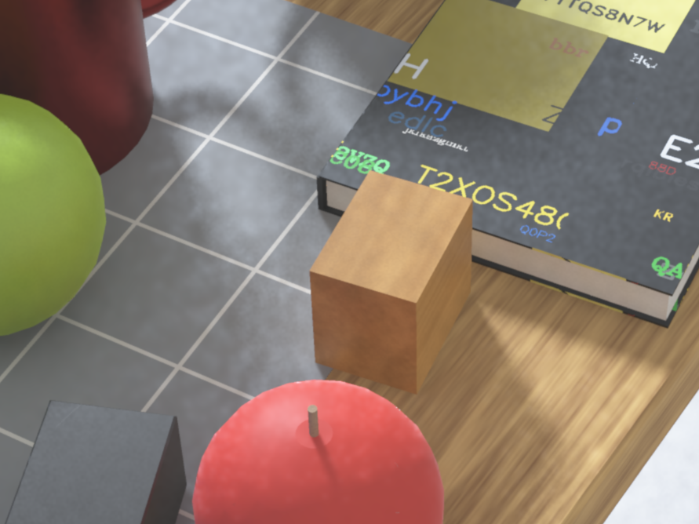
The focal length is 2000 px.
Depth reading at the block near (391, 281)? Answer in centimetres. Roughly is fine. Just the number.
58
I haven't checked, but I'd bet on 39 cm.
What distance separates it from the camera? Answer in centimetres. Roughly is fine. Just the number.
58
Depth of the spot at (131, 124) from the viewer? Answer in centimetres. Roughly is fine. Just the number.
67
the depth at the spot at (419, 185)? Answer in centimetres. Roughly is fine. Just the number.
60
